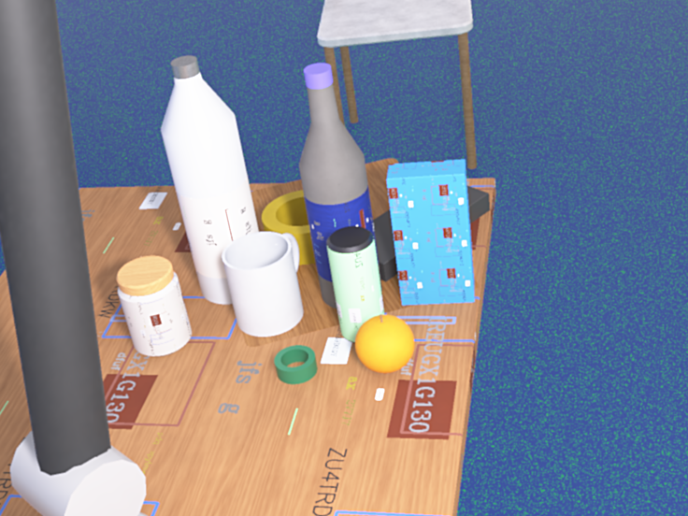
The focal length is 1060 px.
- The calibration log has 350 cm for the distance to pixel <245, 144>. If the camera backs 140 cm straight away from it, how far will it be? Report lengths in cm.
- 490 cm
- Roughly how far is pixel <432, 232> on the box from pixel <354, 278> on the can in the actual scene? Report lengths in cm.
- 11.2 cm
